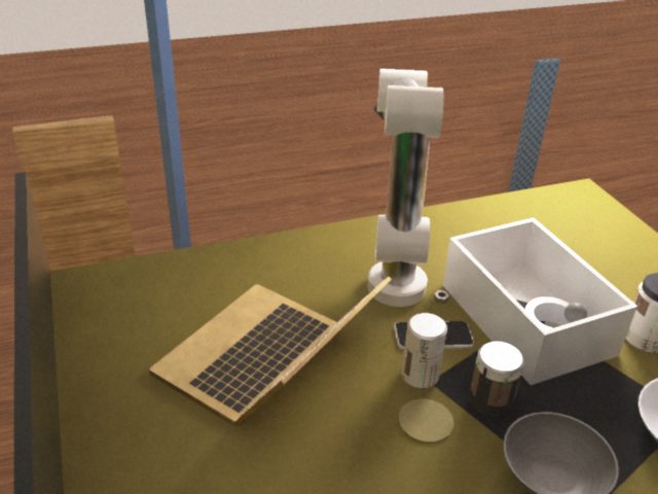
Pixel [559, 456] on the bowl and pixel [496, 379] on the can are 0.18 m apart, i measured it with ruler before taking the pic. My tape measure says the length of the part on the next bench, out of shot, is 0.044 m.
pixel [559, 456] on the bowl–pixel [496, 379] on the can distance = 0.18 m
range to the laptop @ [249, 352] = 1.487 m
